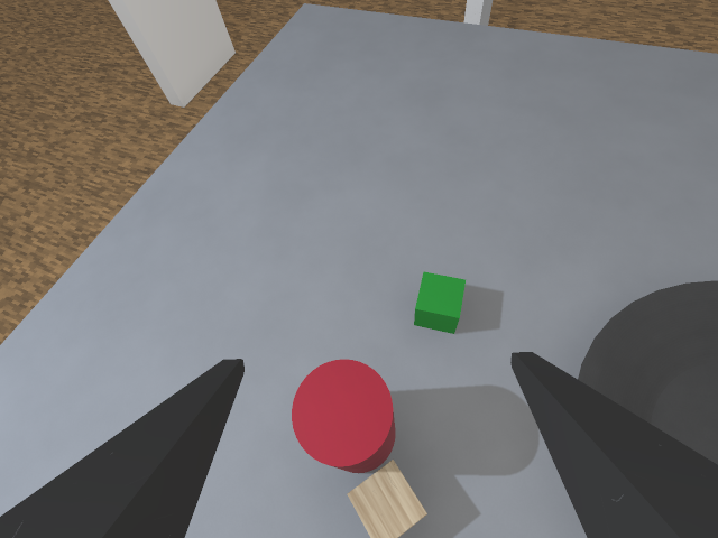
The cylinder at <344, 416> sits 16.9 cm from the camera.
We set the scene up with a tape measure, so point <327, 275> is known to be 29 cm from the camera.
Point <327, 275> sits 29 cm from the camera.
